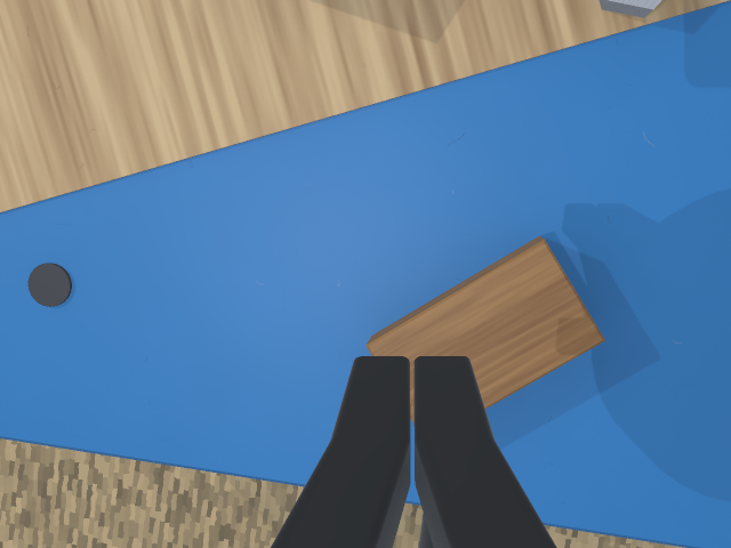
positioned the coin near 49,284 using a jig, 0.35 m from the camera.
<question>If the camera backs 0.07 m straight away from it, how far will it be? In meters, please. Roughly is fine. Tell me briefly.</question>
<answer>That comes to 0.42 m.</answer>
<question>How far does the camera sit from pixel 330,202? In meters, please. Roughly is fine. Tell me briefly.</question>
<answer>That's 0.33 m.</answer>
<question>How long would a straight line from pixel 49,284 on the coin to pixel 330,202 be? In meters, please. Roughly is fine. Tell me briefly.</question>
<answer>I get 0.12 m.</answer>
